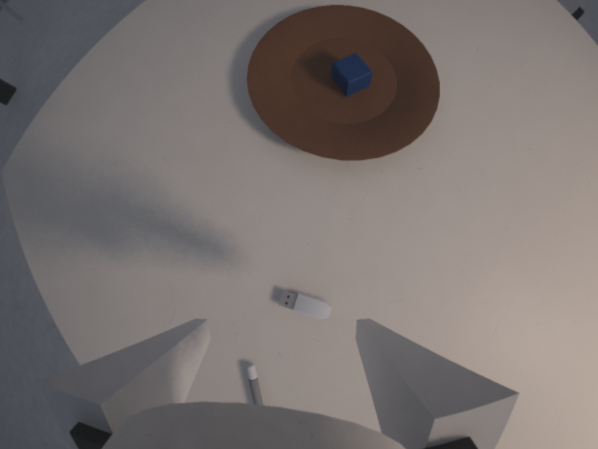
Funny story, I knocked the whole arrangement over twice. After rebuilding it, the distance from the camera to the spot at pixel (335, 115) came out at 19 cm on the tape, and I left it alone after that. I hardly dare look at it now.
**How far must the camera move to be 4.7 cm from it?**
14.3 cm.

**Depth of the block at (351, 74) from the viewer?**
17.1 cm.

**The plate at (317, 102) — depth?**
19.2 cm.

